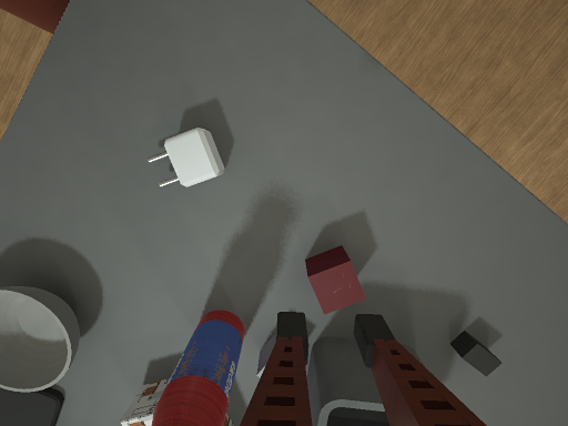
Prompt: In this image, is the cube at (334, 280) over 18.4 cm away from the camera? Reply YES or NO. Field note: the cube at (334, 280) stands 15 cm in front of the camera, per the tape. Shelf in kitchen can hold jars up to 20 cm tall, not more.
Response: NO.

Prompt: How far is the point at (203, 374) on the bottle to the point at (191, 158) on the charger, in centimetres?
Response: The point at (203, 374) on the bottle and the point at (191, 158) on the charger are 10.6 cm apart.

